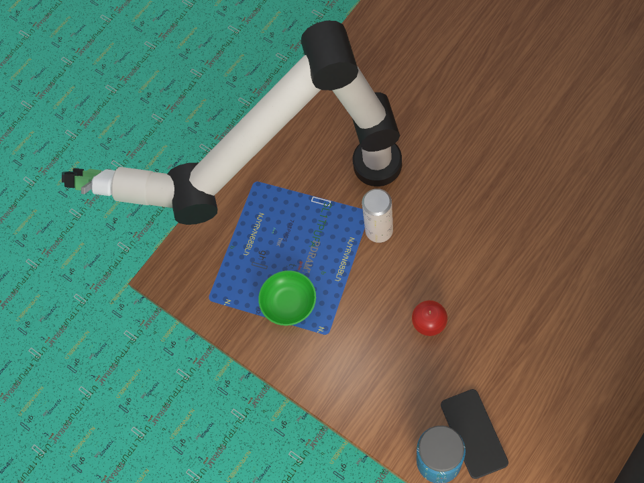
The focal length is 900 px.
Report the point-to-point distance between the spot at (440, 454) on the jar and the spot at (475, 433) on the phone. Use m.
Around 0.15 metres
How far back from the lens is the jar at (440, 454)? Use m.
Around 1.41 metres
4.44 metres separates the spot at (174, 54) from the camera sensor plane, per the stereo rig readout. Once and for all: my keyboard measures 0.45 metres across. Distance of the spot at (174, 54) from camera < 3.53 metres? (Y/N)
N
